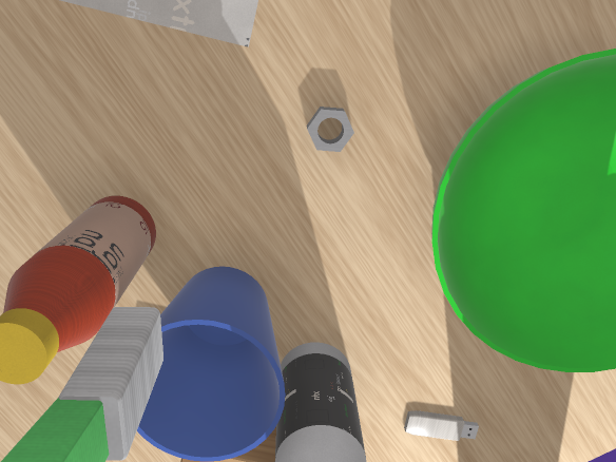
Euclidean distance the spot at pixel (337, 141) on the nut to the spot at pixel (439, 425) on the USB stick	23.2 centimetres
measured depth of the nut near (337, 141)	35 centimetres
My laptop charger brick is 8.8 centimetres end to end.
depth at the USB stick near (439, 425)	43.1 centimetres
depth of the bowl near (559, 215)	38 centimetres
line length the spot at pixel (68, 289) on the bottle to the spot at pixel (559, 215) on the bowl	30.7 centimetres
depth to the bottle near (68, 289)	26.1 centimetres
